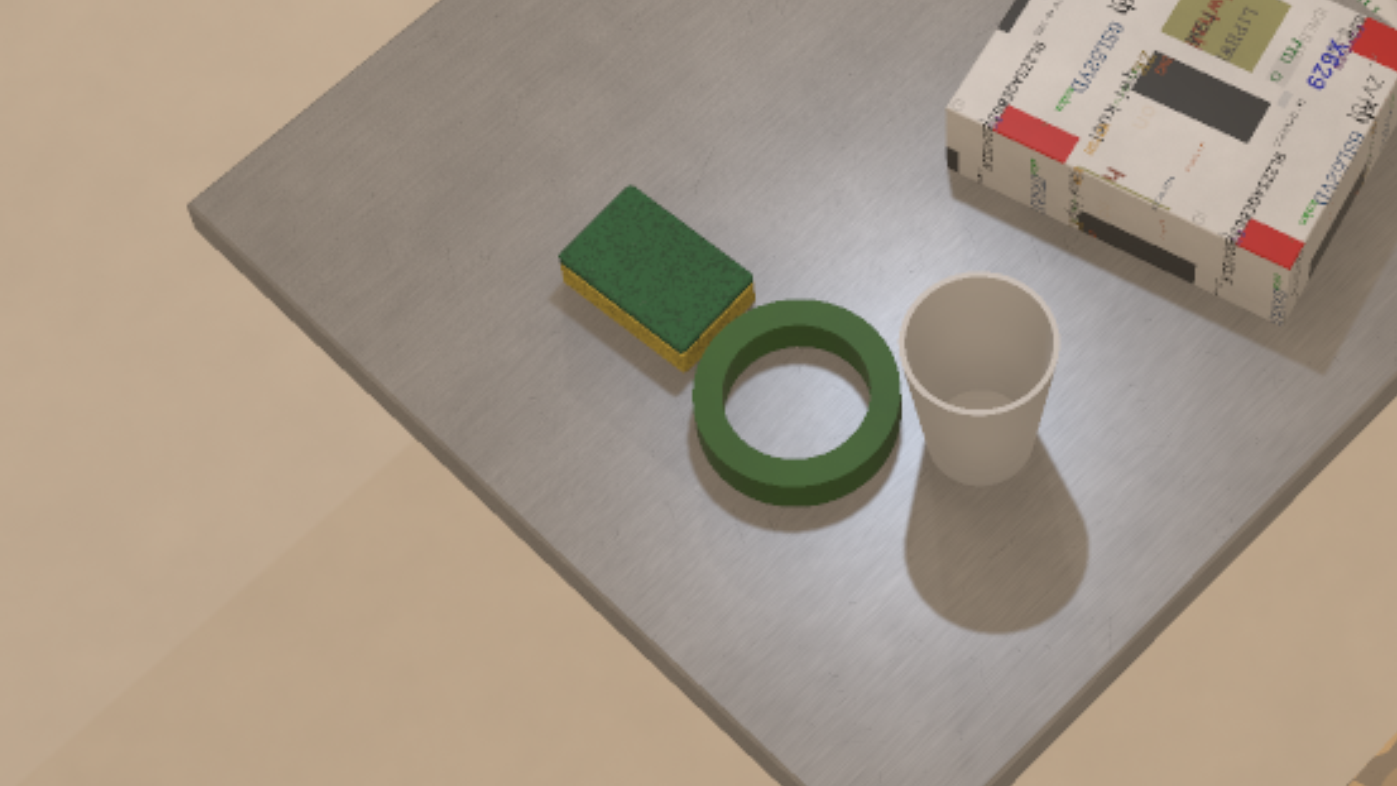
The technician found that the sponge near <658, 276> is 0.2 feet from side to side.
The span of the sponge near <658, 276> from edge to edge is 0.2 feet.
